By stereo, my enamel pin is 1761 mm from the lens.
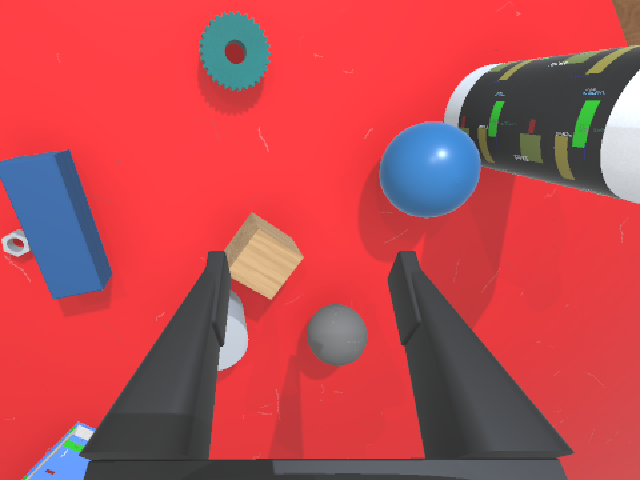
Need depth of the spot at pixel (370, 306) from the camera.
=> Close to 283 mm.
